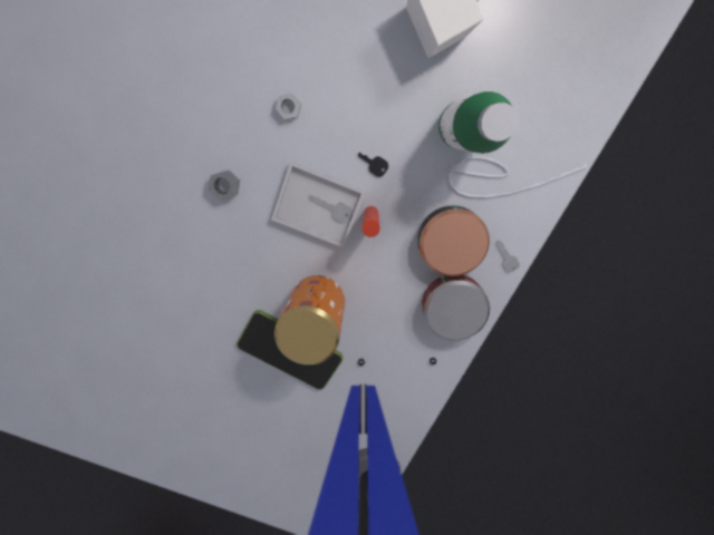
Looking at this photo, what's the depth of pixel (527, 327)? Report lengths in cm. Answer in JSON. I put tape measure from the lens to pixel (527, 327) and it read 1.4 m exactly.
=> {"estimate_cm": 140}
